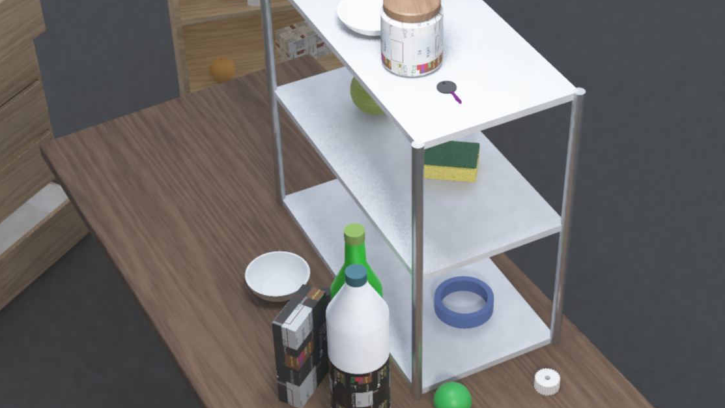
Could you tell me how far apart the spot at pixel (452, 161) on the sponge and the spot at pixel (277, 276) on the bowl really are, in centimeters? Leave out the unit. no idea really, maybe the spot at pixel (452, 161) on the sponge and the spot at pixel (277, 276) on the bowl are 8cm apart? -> 40
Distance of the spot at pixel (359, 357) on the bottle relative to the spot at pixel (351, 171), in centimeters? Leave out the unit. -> 34
